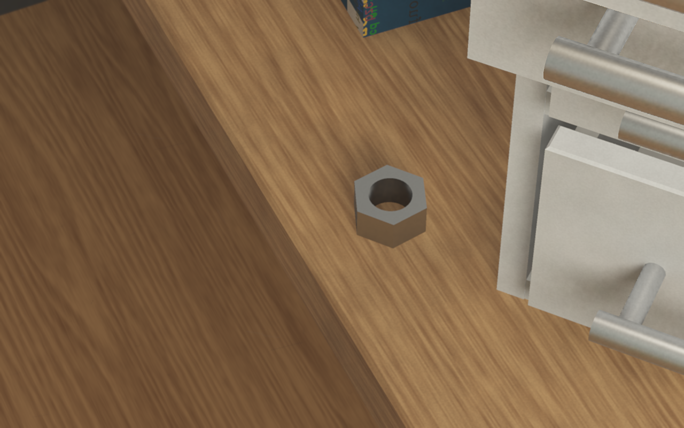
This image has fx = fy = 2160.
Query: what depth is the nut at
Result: About 80.7 cm
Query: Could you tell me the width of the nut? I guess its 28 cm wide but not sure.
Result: About 2.6 cm
